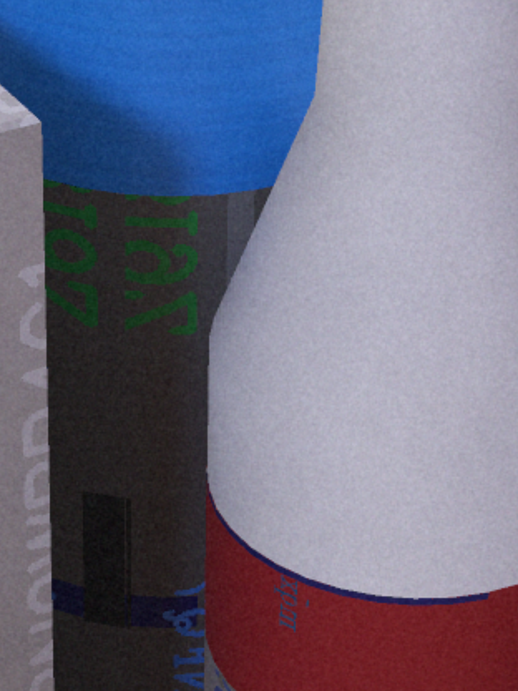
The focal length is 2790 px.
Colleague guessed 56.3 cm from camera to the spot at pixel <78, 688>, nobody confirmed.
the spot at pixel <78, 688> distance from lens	46.9 cm.
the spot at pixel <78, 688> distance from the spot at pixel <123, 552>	3.1 cm.
